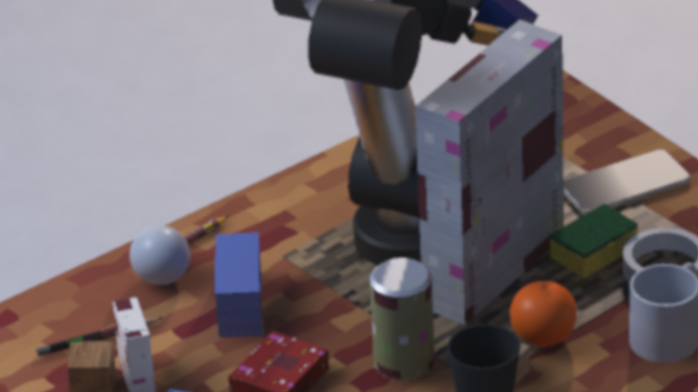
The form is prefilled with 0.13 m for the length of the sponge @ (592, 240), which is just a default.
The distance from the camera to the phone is 4.16 m.
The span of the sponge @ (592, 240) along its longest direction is 0.09 m.
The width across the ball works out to 0.07 m.
